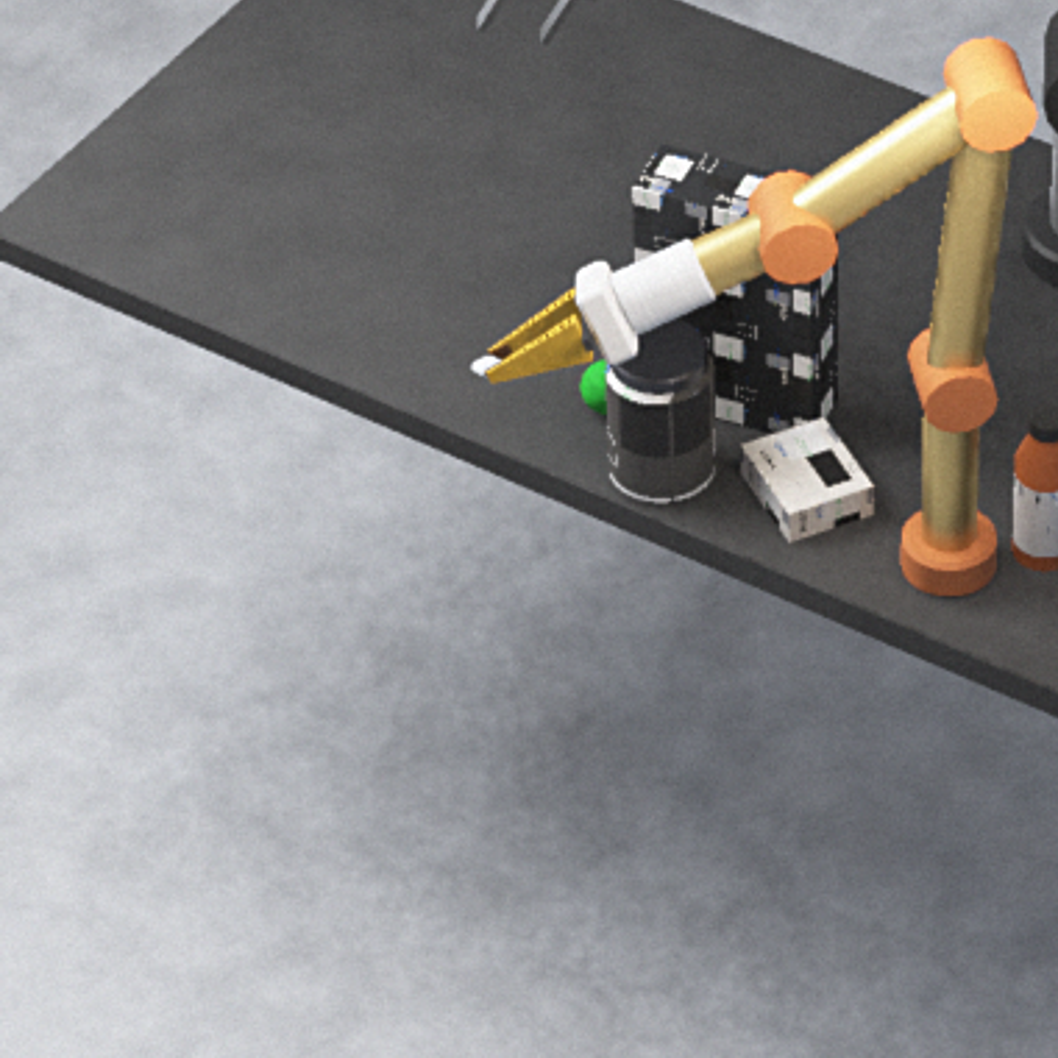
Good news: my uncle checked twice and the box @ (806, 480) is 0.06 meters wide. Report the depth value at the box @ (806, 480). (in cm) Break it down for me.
Actual size = 6.0 cm, as given
Edge pixels: (758, 496), (856, 463)
Size in pixels = √((856 − 758)² + (496 − 463)²) = 103 px
Focal length ≈ 5670 px
Depth = focal length × actual size ÷ size in pixels = 5670 × 6.0 ÷ 103 = 330.3 cm
